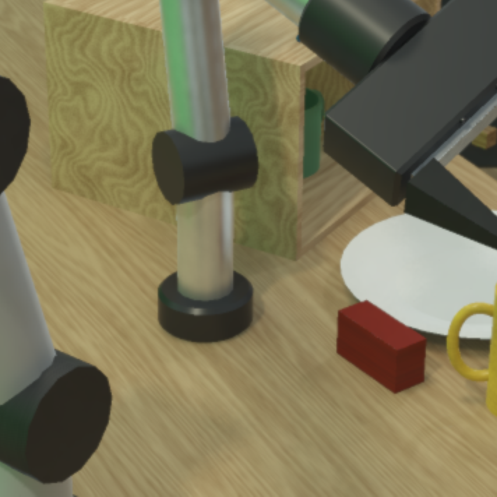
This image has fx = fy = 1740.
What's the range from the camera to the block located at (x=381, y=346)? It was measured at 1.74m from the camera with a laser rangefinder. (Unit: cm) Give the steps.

Distance from the camera ≈ 174.0 cm (given)
No estimate is needed, so the answer is 174.0 cm.
